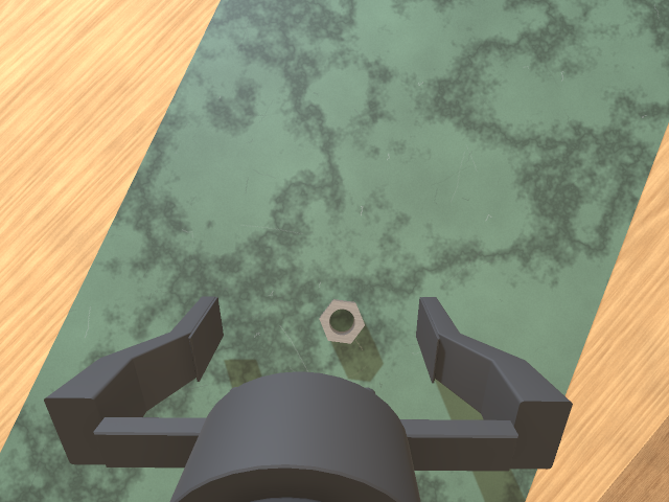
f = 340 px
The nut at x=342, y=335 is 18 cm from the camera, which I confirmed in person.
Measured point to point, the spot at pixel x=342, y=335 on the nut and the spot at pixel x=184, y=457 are 9.1 cm apart.
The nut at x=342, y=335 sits 18 cm from the camera.
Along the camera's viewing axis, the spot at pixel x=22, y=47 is 20.2 cm out.
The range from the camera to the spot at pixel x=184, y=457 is 10.8 cm.
